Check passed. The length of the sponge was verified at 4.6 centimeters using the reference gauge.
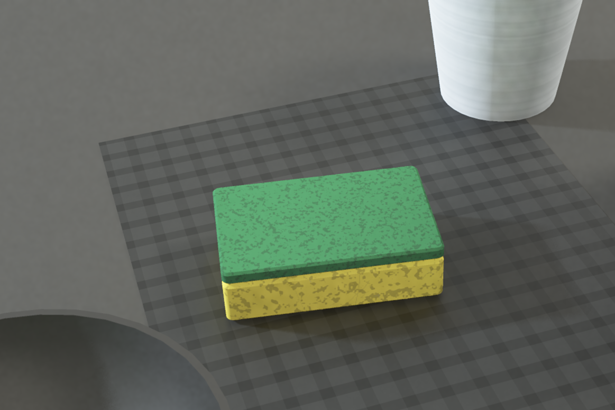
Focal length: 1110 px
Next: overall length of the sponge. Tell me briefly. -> 4.6 centimeters.
